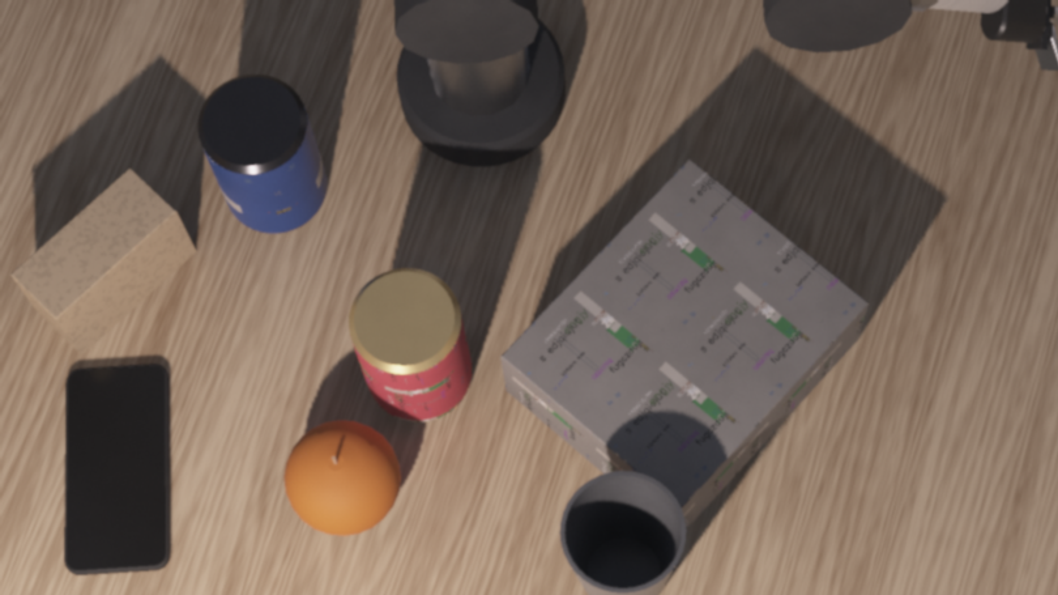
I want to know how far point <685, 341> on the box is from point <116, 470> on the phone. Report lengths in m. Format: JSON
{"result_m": 0.4}
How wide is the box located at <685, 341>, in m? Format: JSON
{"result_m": 0.2}
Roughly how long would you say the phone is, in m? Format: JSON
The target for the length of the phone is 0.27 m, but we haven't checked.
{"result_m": 0.15}
